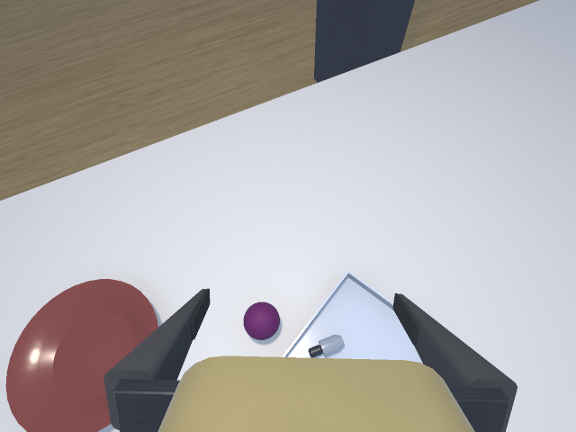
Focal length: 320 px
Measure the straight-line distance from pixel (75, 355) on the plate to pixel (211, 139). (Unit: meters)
Approx. 0.333 m
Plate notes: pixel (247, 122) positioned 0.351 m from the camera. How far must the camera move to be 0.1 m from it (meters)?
0.251 m
